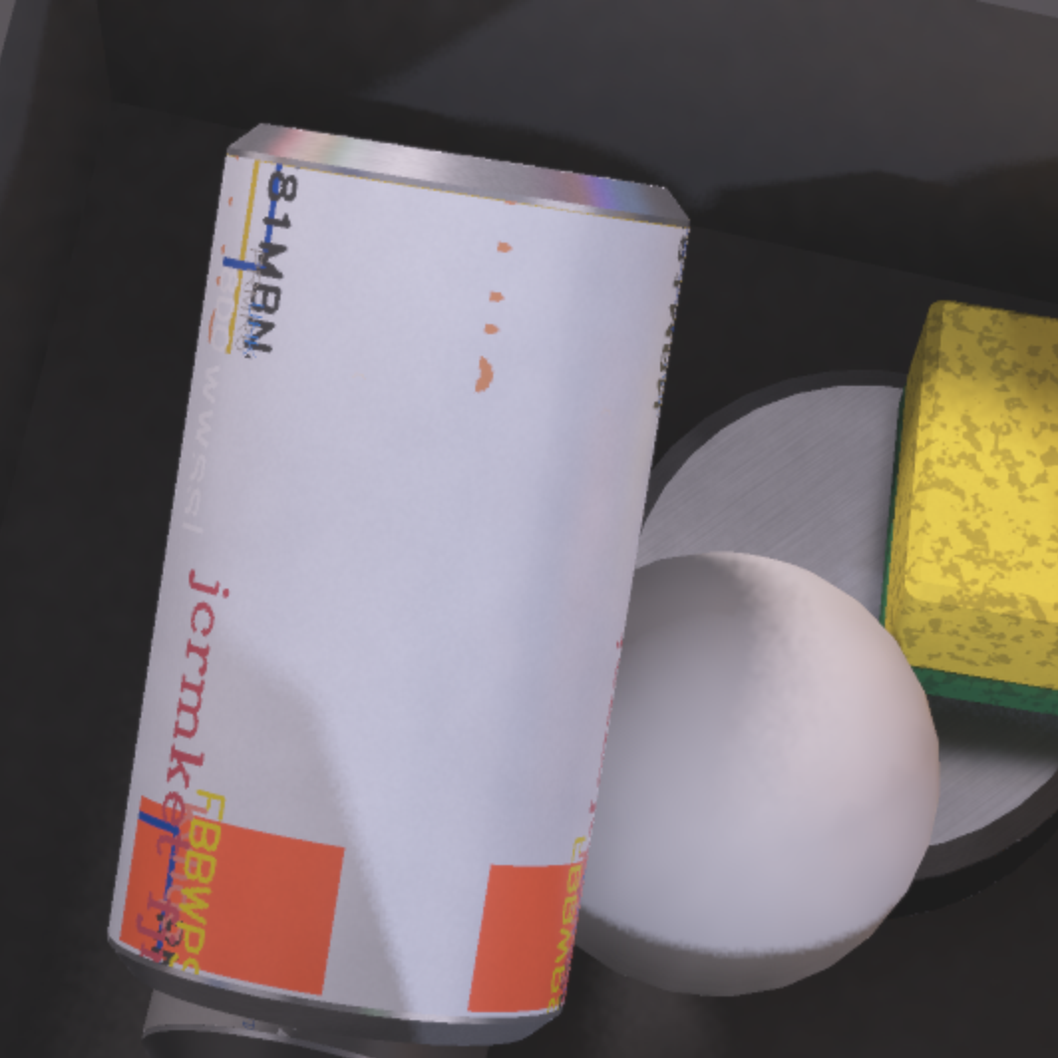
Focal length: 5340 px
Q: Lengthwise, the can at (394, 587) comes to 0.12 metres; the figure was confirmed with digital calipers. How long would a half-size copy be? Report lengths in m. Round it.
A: 0.06 metres.
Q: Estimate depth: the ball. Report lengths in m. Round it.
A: About 0.76 metres.
